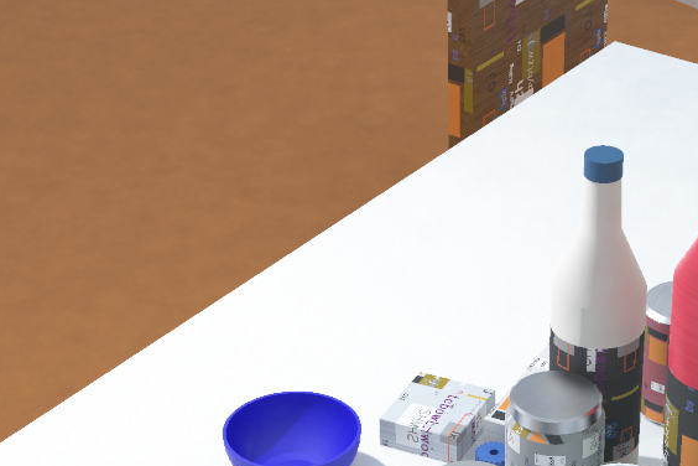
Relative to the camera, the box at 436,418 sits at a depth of 1.75 m.
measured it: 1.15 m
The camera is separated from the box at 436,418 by 1.15 m.
